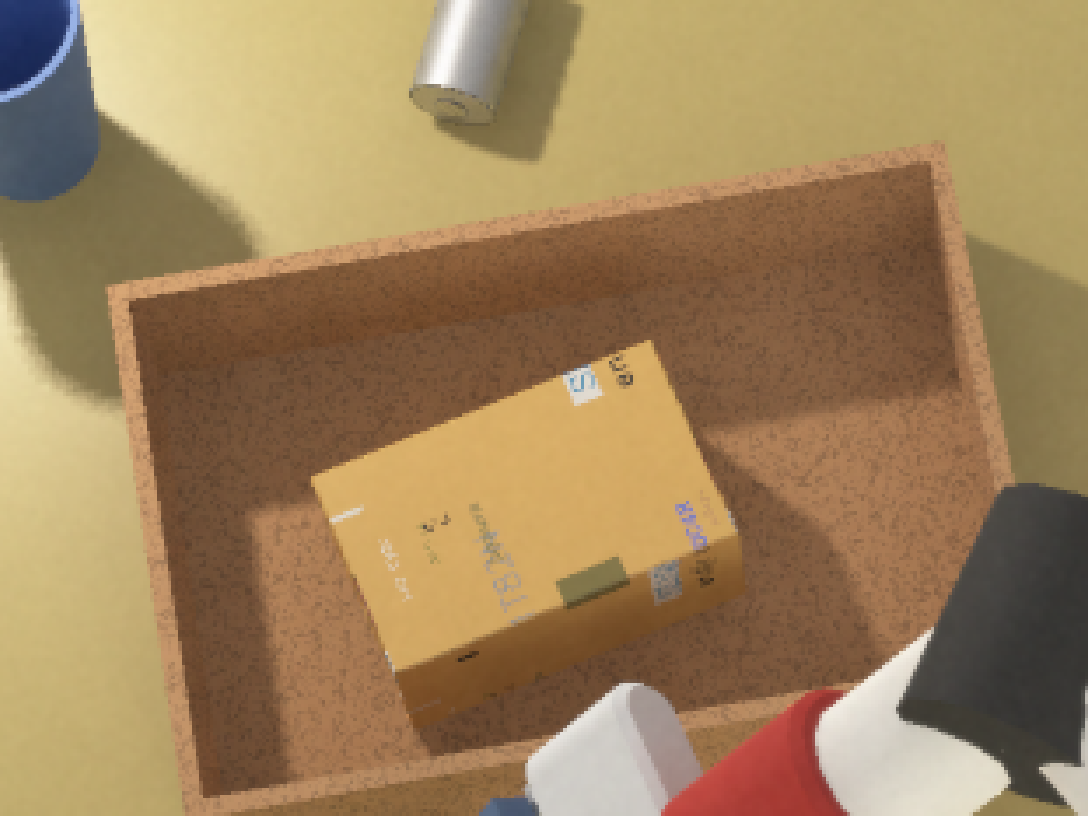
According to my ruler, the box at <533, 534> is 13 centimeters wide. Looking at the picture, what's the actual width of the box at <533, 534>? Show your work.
Real size = 13.0 cm (from the question)
No estimate is needed, so the answer is 13.0 cm.
